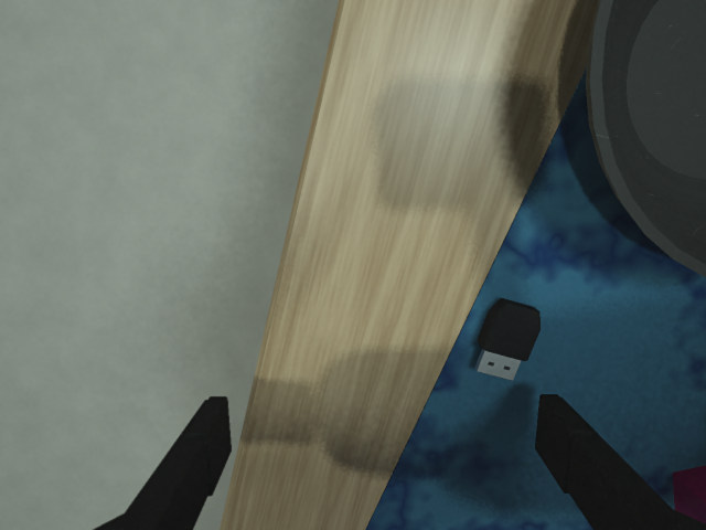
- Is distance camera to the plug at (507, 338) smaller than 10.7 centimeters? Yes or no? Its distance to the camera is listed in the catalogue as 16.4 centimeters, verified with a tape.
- no
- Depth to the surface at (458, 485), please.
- 19 centimeters from the camera.
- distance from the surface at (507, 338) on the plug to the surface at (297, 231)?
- Straight line: 8.8 centimeters.
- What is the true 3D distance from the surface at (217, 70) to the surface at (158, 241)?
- Straight line: 34.8 centimeters.
